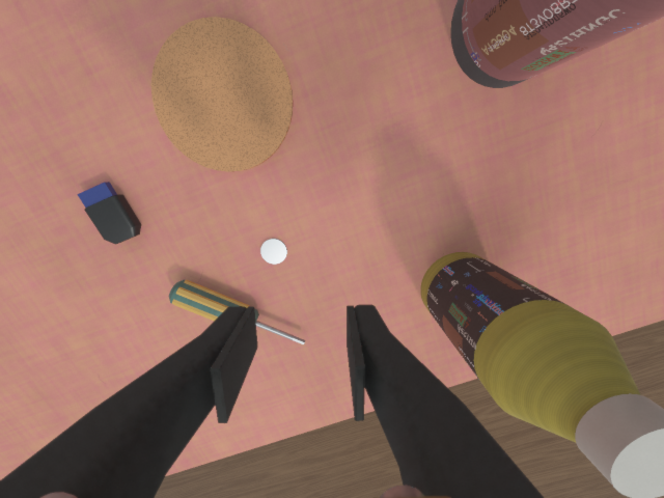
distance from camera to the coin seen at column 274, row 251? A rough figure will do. 8 in.
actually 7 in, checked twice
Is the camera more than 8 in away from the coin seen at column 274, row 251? No.
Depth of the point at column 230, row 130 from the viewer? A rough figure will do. 6 in.
